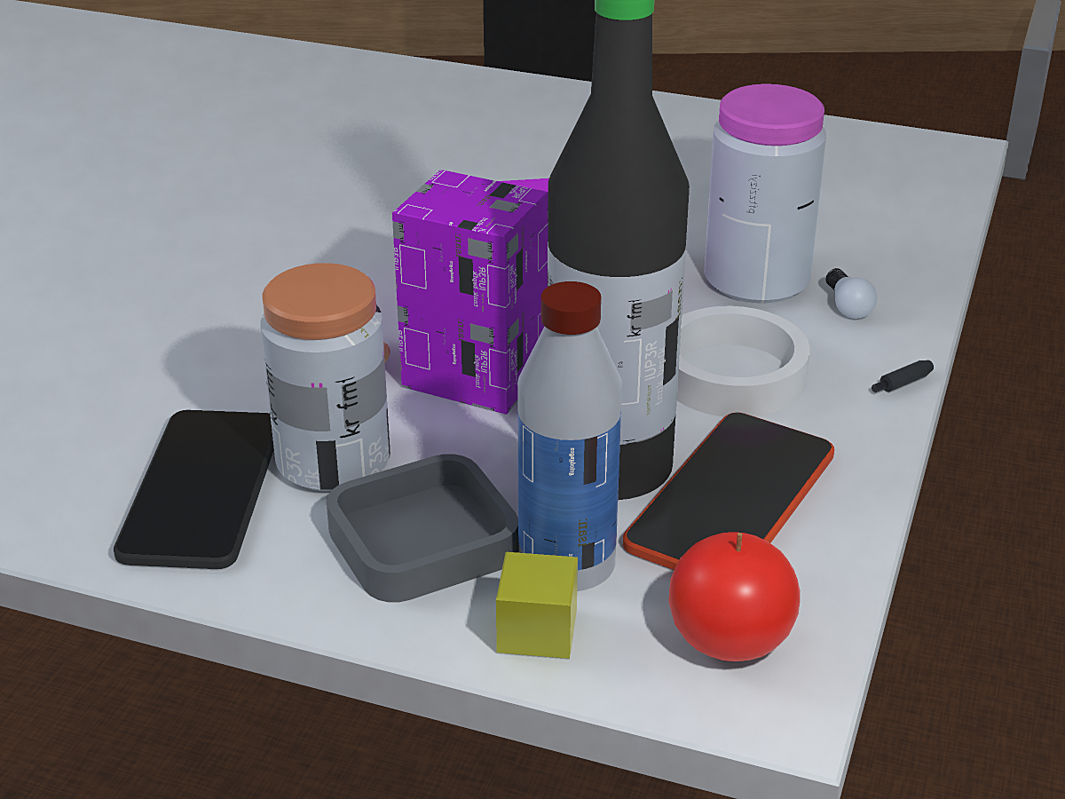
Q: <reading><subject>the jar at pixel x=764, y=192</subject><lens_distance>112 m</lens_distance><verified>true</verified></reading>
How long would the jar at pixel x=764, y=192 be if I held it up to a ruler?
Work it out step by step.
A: 112 m can't be right, so I'll go by the picture.
Depth ≈ 111.7 cm
Opposite edges: (753, 302), (774, 84)
Size in the image = √((774 − 753)² + (302 − 84)²) = 219 px
Focal length ≈ 1640 px
Physical size = depth × size in the image / focal length = 111.7 × 219 / 1640 = 14.9 cm
